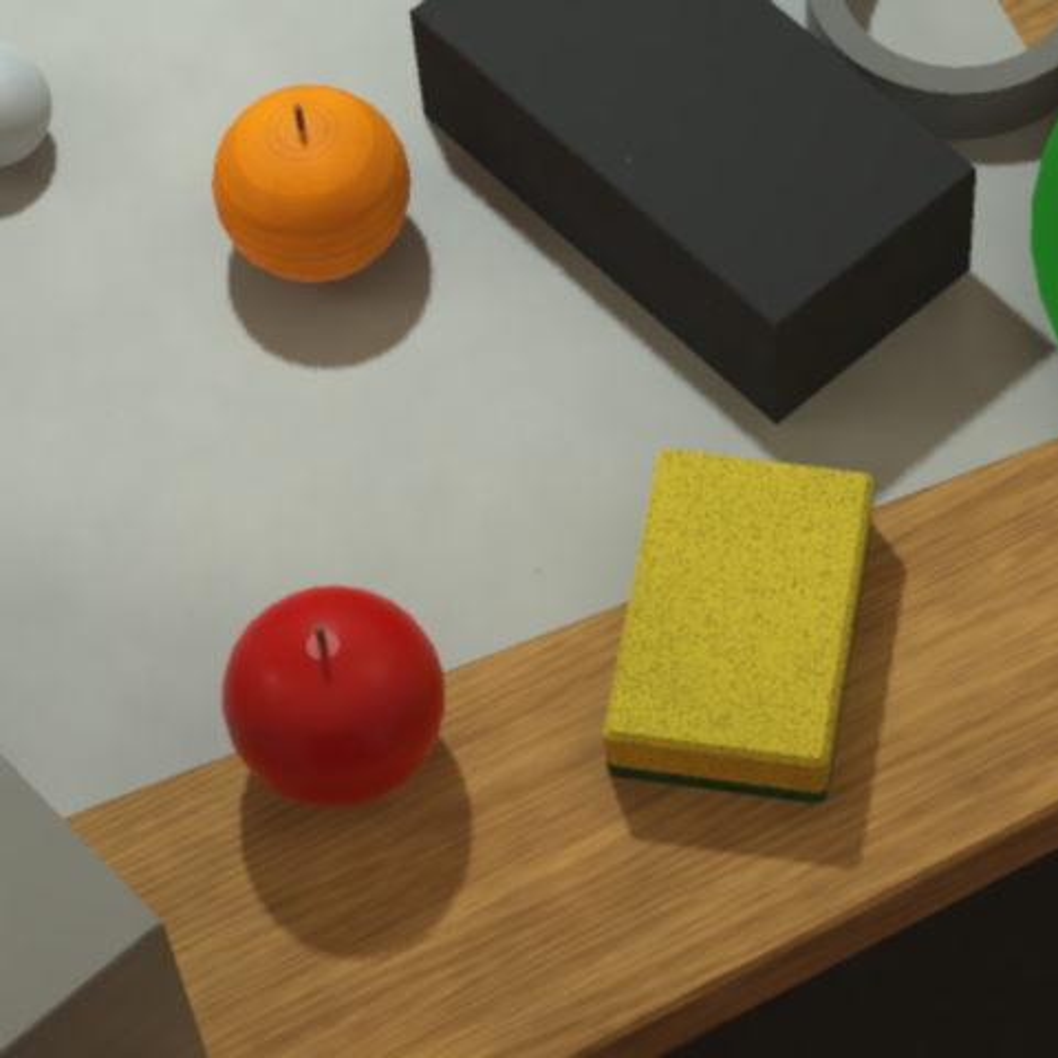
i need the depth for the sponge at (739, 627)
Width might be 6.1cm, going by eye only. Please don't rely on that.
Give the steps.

True span ≈ 6.5 cm
Edge pixels: (628, 607), (852, 643)
Apparent span = sqrt((852 - 628)^2 + (643 - 607)^2) = 227 px
Focal length ≈ 3800 px
Depth = focal length * true span / apparent span = 3800 * 6.5 / 227 = 108.8 cm
